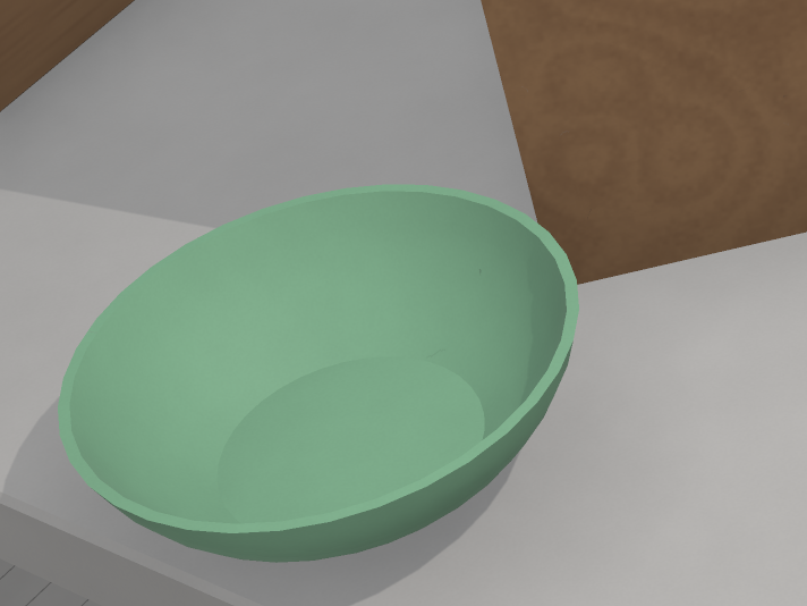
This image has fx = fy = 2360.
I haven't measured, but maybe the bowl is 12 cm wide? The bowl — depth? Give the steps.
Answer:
Physical size ≈ 12.6 cm
Opposite edges: (79, 474), (574, 276)
Apparent size = √((574 − 79)² + (474 − 276)²) = 533 px
Depth = focal length × physical size ÷ apparent size = 2360 × 12.6 ÷ 533 = 55.8 cm
